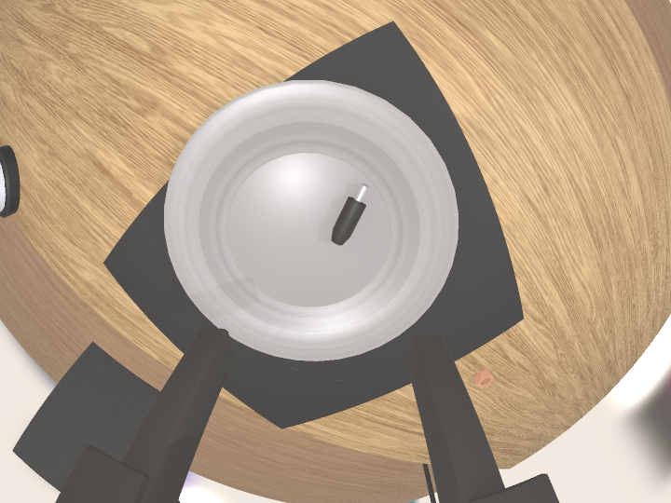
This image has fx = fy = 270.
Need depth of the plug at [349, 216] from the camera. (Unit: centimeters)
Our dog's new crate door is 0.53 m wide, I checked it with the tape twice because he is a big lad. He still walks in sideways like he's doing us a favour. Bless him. About 15.3 cm.
